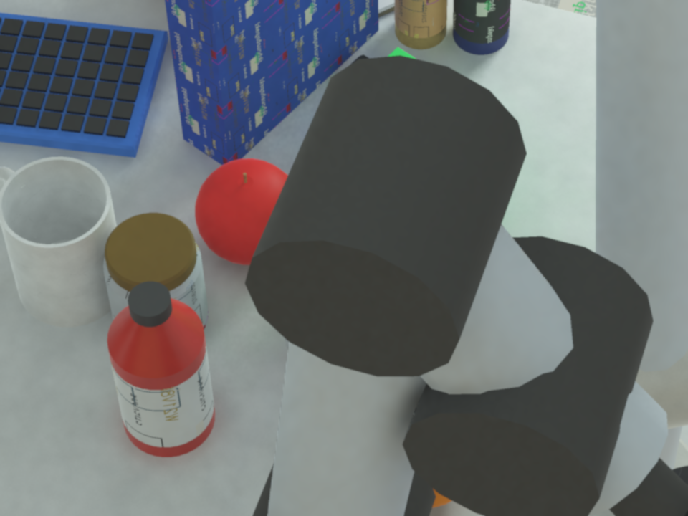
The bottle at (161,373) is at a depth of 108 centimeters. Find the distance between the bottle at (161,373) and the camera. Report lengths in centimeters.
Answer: 108 centimeters
